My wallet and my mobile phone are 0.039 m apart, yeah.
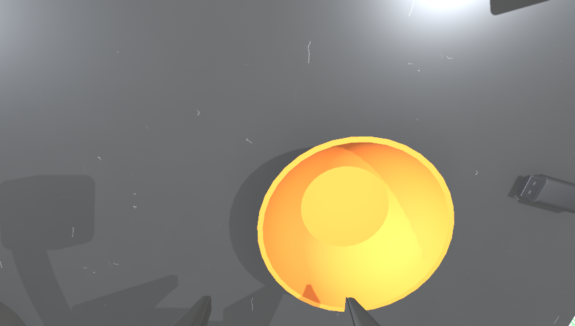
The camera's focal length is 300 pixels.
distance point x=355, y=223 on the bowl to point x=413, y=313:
0.094 m.
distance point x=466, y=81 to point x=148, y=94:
0.19 m.
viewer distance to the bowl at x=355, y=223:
0.201 m.
